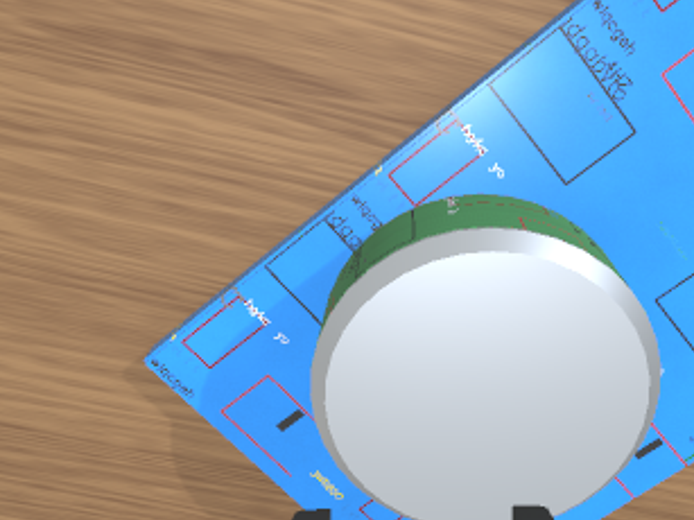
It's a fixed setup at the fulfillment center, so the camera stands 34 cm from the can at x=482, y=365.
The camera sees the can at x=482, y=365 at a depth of 34 cm.
